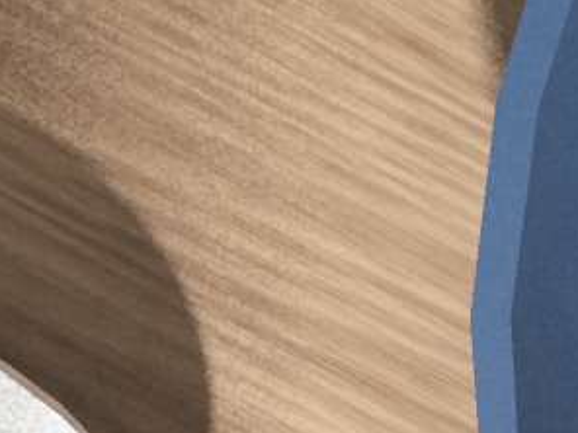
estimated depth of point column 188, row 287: 12.6 cm
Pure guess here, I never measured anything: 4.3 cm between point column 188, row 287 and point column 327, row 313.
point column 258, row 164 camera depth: 12.2 cm
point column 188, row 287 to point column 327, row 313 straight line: 1.7 cm
